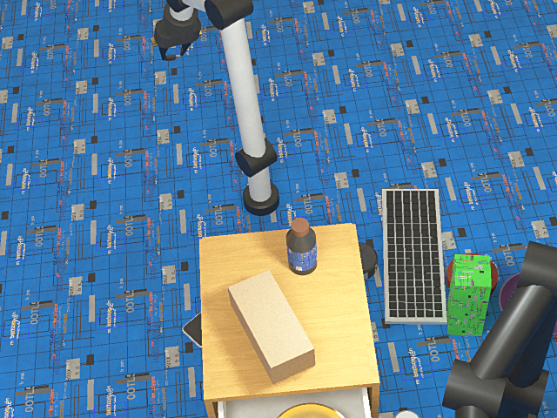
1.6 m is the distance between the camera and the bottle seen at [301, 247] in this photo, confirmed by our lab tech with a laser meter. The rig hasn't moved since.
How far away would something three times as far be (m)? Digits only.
4.8
